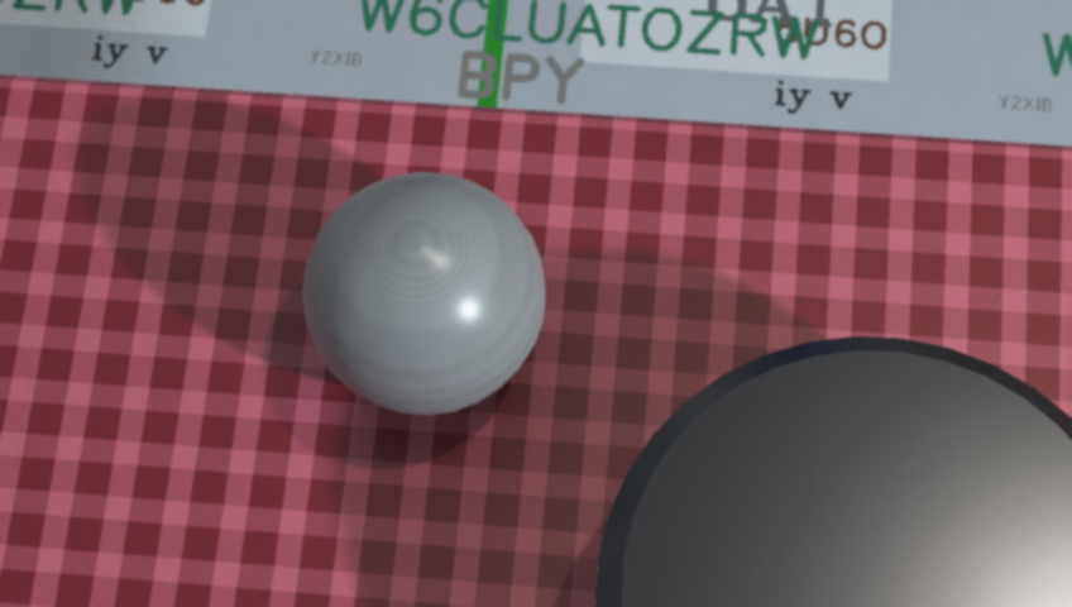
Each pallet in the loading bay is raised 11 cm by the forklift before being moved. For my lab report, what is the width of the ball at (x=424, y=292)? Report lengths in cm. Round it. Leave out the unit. 4
